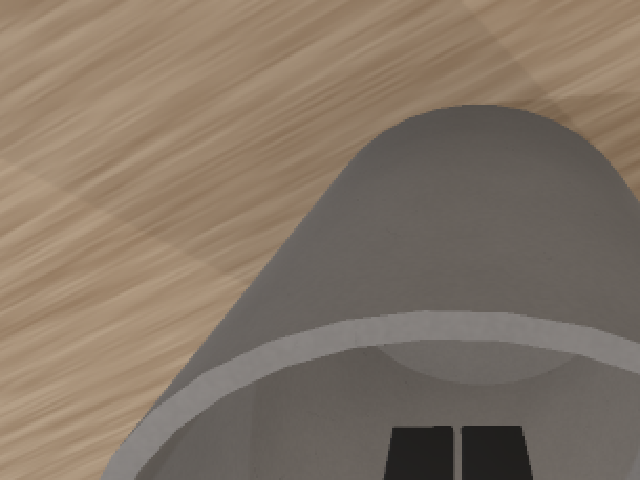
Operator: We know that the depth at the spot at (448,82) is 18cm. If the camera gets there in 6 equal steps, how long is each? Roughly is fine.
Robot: 3cm.
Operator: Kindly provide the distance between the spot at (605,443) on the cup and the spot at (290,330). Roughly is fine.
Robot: 10cm.
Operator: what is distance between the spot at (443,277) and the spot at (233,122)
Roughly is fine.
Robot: 10cm.
